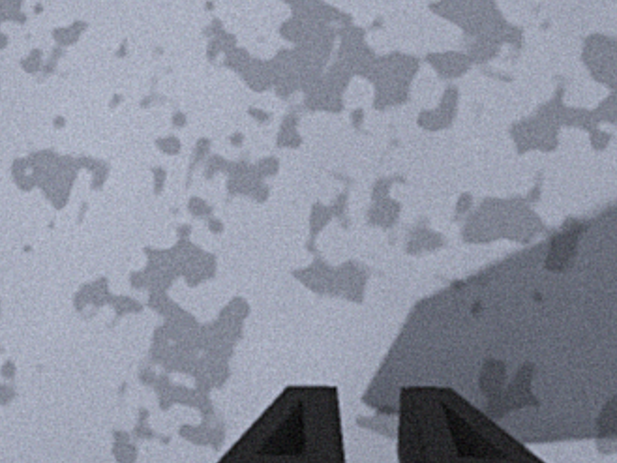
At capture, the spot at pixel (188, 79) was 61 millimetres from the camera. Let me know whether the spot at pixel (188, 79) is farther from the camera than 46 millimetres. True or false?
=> True.
